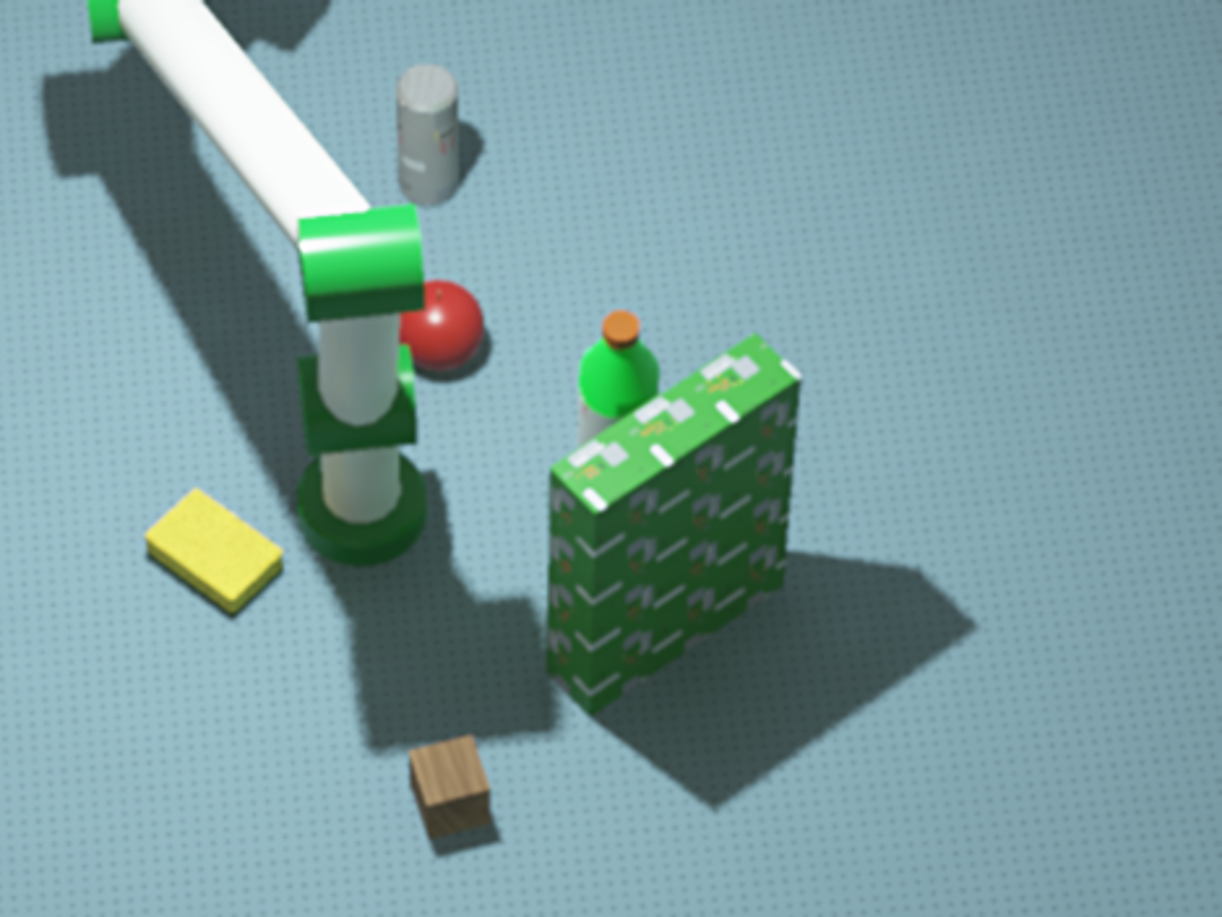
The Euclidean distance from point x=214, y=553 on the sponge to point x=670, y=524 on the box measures 0.42 metres.
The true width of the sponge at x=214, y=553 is 0.07 metres.
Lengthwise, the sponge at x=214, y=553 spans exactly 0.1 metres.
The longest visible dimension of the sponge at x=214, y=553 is 0.1 metres.
